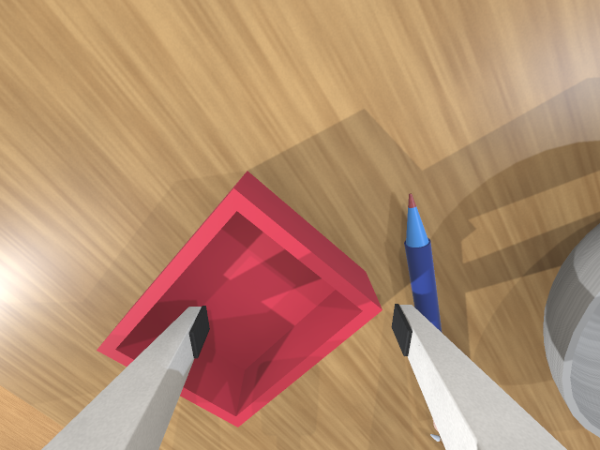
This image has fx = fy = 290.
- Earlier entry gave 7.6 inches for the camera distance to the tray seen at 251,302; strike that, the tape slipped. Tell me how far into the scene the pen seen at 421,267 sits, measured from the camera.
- 4.9 inches
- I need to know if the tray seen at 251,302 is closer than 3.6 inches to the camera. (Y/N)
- N
